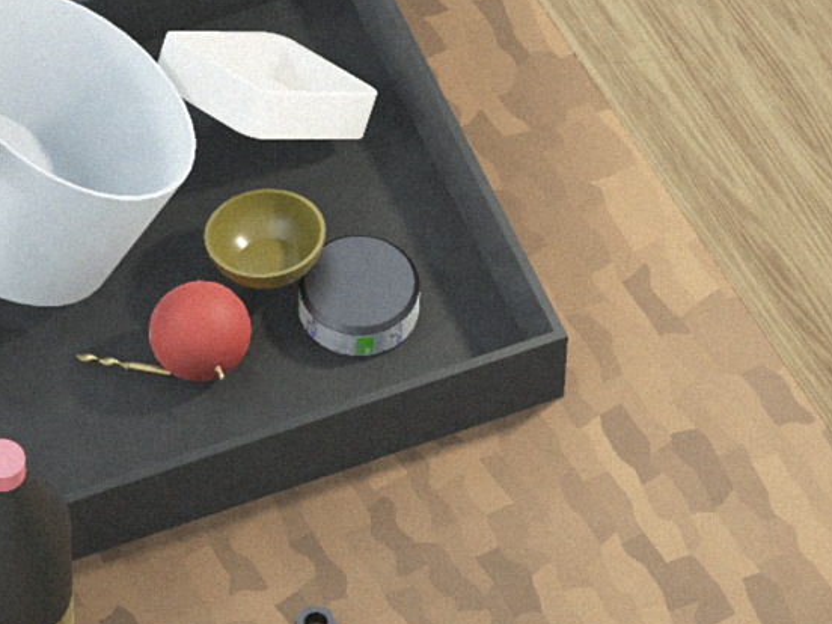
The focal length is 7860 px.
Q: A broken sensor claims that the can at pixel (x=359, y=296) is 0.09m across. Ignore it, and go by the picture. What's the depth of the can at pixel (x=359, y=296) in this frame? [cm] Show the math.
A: Real span ≈ 8.3 cm
Opposite edges: (299, 295), (418, 295)
Span in the image = 418 - 299 = 119 px
Distance from the camera = focal length * real span / span in the image = 7860 * 8.3 / 119 = 548.2 cm
